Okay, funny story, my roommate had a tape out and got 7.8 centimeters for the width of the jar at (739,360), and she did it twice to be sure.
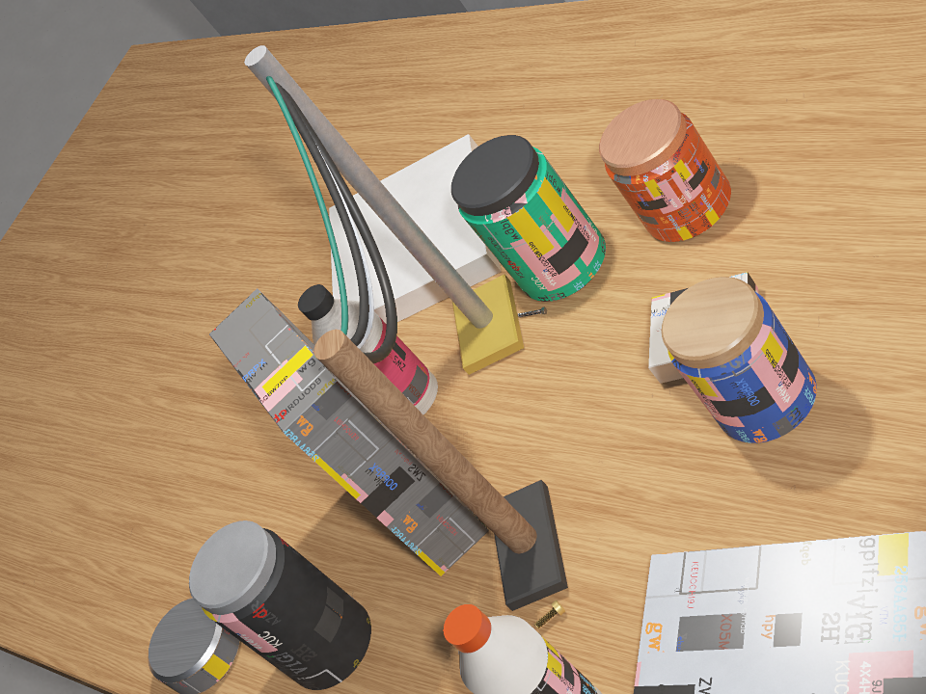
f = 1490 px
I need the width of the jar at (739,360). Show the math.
Actual size: about 7.8 cm (as stated)
There's nothing to calculate: the width is 7.8 cm.
